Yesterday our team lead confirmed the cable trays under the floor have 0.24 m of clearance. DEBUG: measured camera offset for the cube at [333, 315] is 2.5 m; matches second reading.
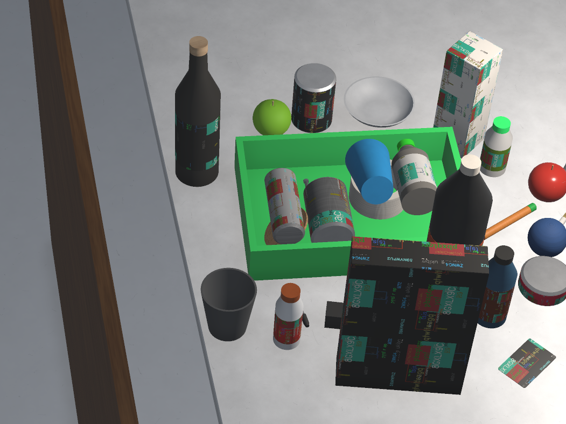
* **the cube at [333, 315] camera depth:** 2.5 m
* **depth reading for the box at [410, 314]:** 2.3 m
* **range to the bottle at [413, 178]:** 2.59 m
